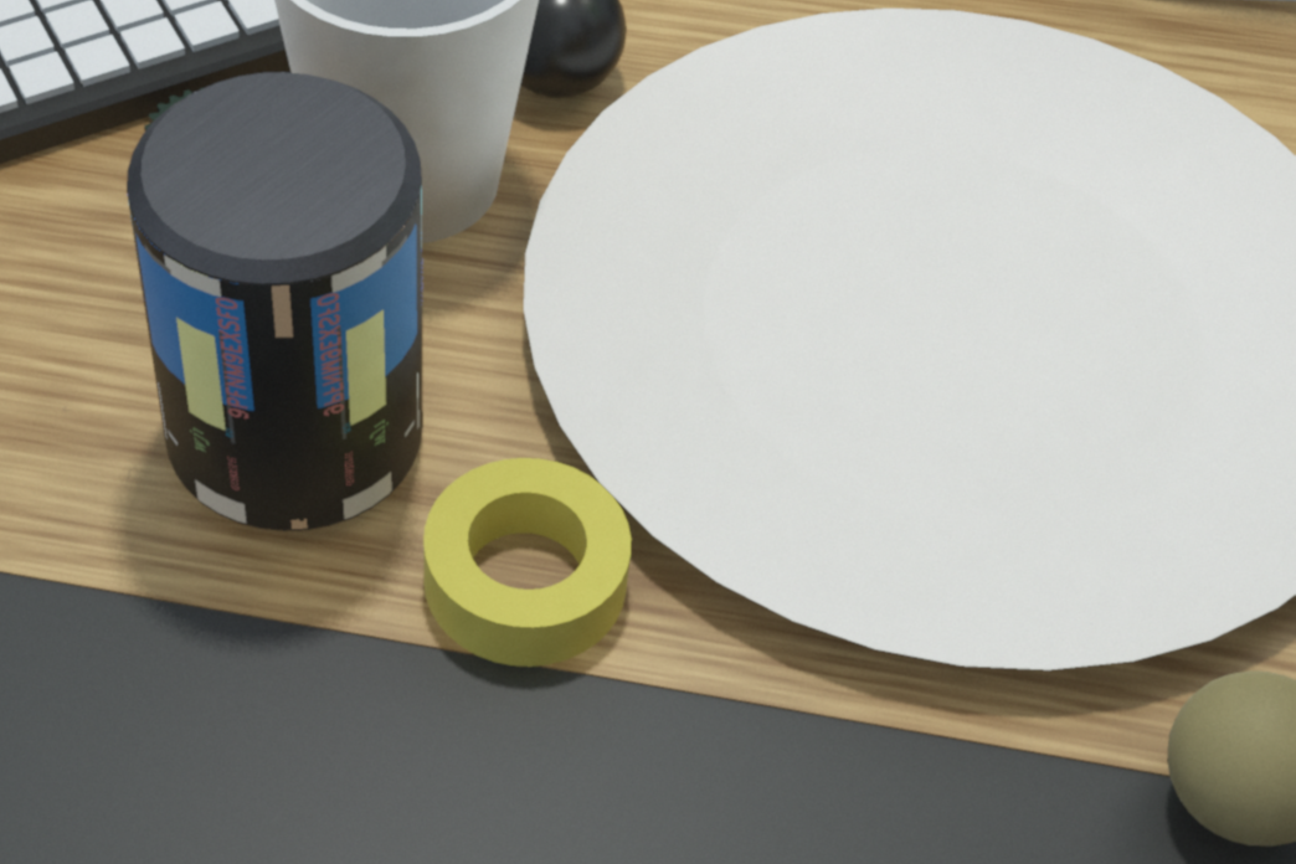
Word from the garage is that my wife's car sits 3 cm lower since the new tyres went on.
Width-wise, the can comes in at 7.1 cm.
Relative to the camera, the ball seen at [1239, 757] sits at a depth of 52.7 cm.
